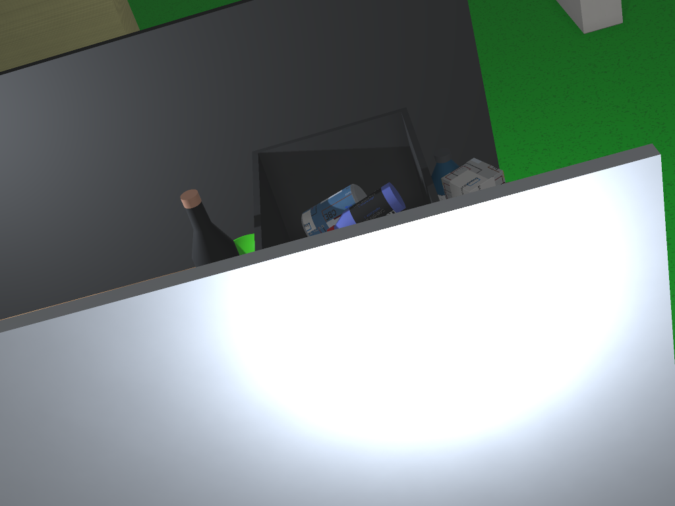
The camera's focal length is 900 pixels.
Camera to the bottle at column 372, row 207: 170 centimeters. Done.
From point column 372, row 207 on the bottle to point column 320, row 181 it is 36 centimeters.
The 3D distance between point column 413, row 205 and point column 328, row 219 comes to 36 centimeters.
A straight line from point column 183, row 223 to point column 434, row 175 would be 76 centimeters long.
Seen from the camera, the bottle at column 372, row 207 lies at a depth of 170 centimeters.
